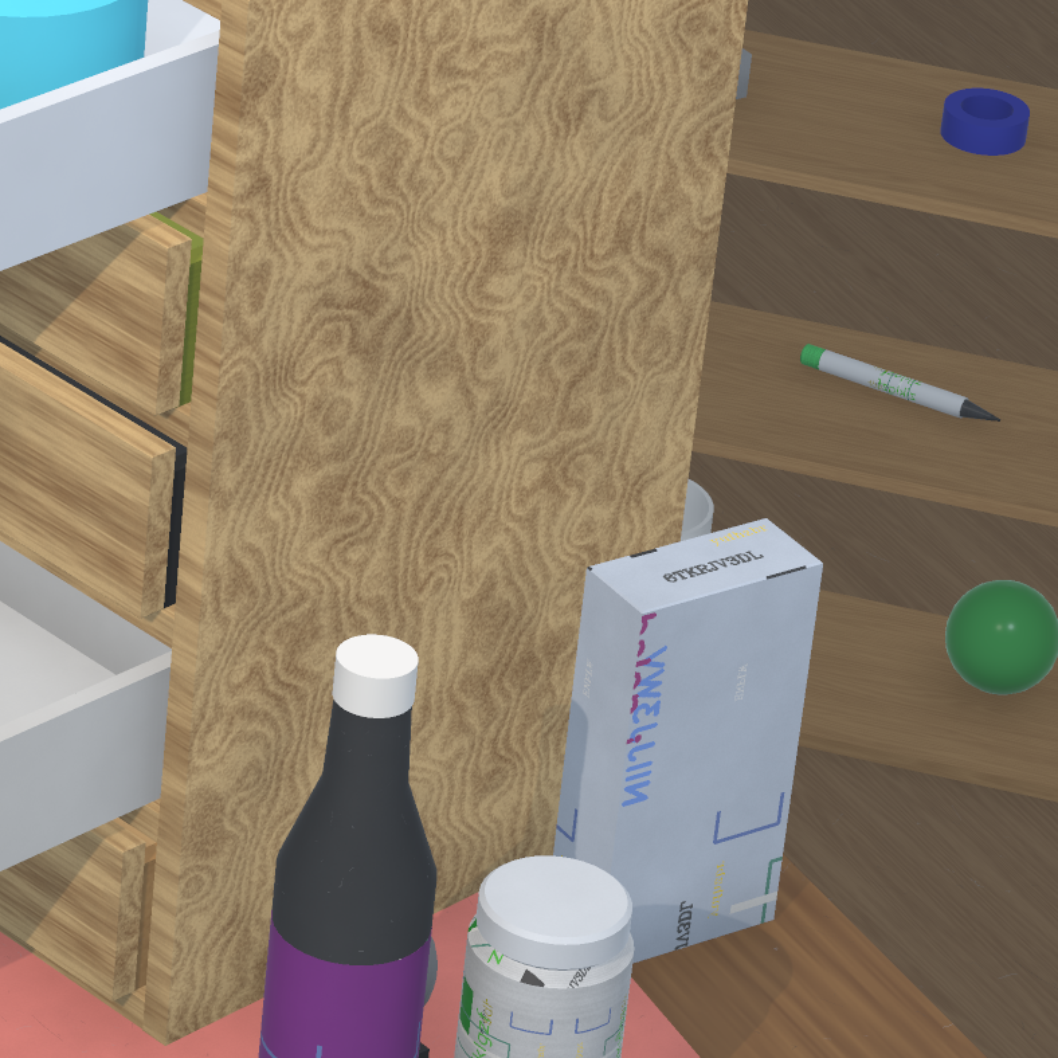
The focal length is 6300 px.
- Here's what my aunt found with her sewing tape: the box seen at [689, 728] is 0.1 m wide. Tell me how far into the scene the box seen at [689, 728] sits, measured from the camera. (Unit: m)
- 2.56 m
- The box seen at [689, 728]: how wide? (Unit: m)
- 0.1 m
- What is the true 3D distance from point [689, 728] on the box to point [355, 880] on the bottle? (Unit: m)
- 0.24 m
